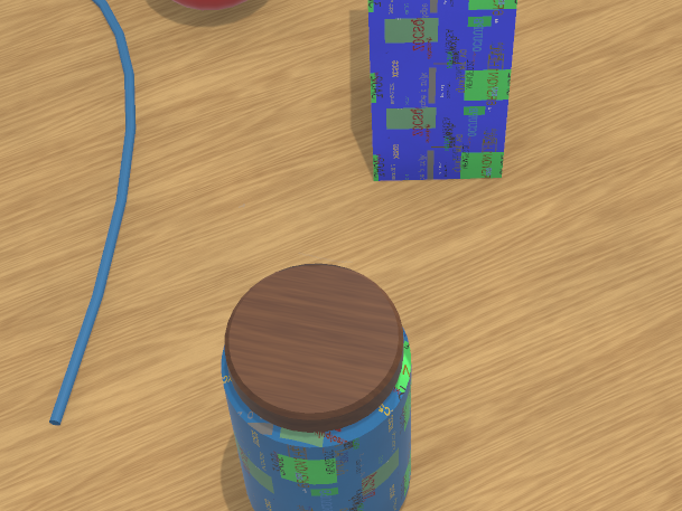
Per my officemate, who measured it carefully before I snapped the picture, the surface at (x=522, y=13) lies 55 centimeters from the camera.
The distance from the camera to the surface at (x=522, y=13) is 55 centimeters.
